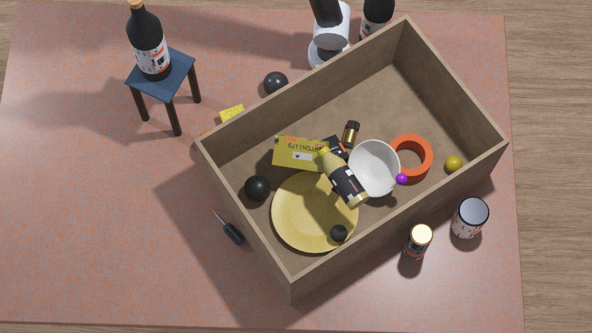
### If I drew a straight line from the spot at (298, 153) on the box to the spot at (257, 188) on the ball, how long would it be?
13 cm

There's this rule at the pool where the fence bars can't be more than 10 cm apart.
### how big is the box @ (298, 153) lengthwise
11 cm

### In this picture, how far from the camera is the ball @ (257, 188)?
210 cm

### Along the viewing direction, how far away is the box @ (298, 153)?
207 cm

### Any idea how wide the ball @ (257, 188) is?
7 cm

